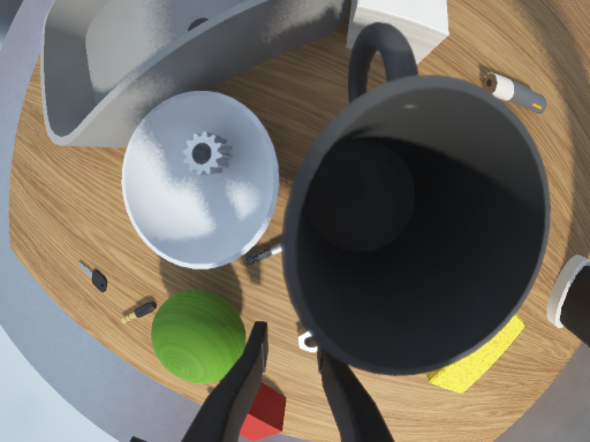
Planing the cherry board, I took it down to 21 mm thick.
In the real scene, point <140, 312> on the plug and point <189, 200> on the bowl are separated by 116 mm, point to point.
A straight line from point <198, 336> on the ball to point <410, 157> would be 158 mm long.
